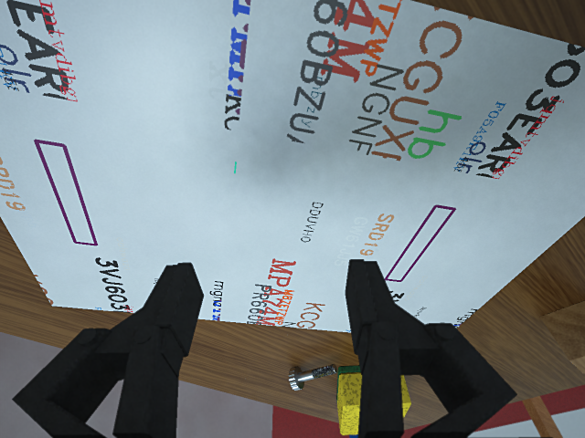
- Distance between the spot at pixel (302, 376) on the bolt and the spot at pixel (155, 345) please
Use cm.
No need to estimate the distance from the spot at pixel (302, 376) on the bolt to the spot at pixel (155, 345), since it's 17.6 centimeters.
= 17.6
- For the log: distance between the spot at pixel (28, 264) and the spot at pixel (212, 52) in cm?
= 13.2
